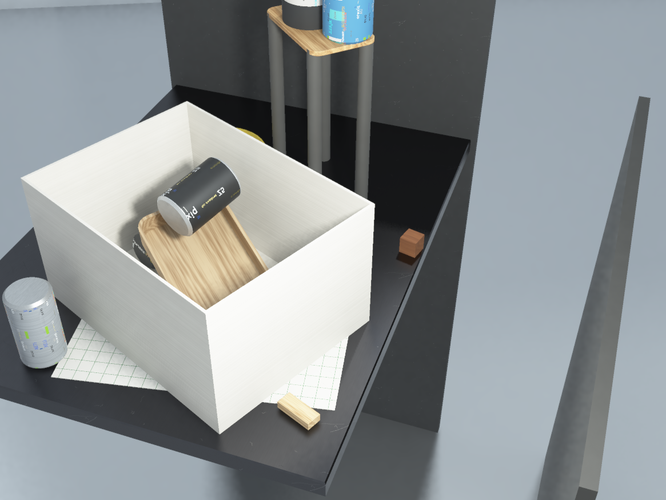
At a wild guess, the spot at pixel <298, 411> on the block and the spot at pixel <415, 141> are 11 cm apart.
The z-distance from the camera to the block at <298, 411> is 117.1 cm.
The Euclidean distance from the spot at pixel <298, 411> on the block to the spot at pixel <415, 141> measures 73.1 cm.
